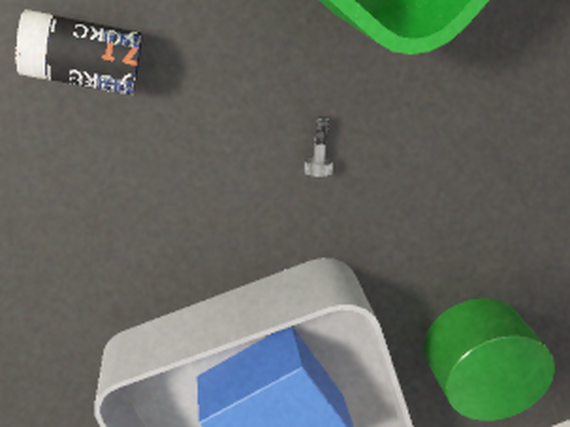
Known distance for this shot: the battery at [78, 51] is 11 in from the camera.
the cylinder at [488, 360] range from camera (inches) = 14
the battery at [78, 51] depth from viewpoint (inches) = 11
